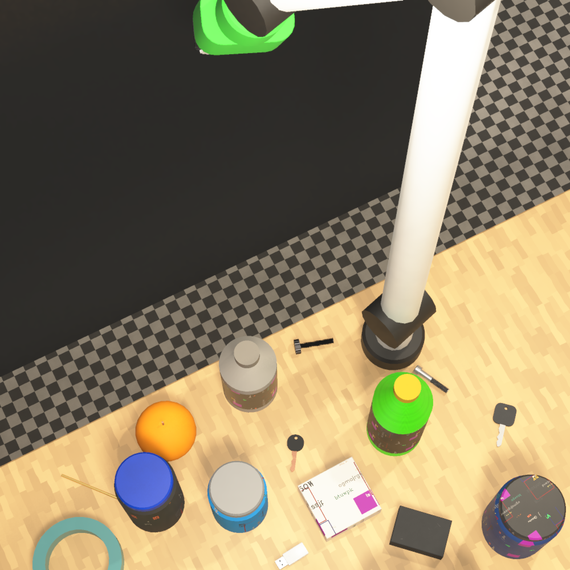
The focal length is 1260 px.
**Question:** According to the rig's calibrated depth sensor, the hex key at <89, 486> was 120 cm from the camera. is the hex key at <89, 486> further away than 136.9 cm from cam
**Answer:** No

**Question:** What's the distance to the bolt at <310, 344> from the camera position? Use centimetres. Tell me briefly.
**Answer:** 124.2 cm from the camera.

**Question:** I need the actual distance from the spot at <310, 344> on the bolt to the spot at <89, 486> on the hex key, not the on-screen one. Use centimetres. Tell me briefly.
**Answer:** Straight line: 25.4 cm.

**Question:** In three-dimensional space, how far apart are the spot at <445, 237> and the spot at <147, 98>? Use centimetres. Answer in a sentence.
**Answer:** It comes to 67.5 cm.

